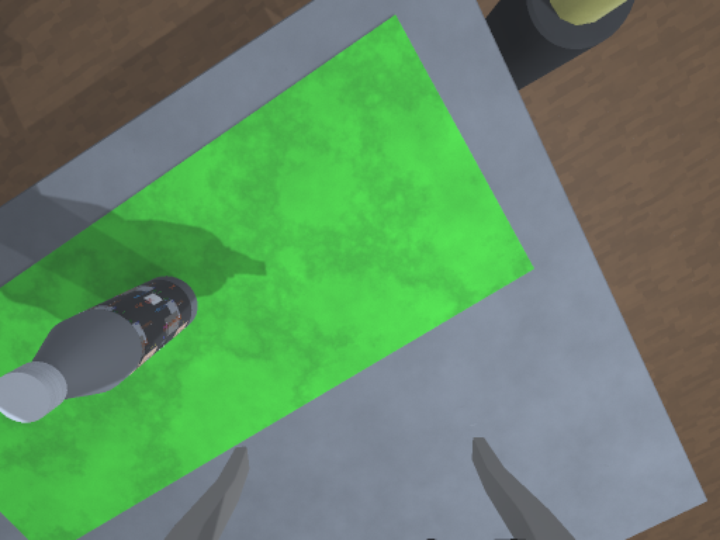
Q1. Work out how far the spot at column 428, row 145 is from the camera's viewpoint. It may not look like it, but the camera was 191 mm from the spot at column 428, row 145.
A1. 191 mm

